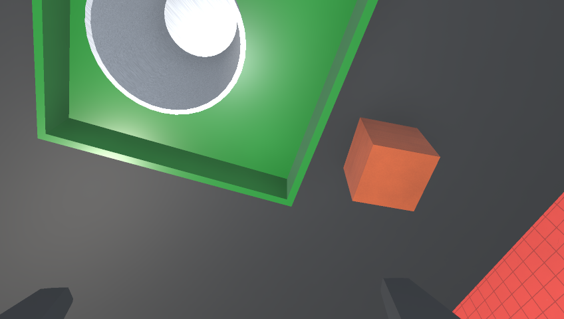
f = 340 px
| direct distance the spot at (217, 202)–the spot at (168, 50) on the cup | 163 millimetres |
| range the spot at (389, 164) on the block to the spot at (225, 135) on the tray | 148 millimetres |
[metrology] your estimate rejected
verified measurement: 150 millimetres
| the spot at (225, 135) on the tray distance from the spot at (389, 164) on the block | 150 millimetres |
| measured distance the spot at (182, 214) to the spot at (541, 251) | 507 millimetres |
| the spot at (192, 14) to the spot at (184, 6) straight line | 8 millimetres |
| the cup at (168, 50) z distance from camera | 262 millimetres |
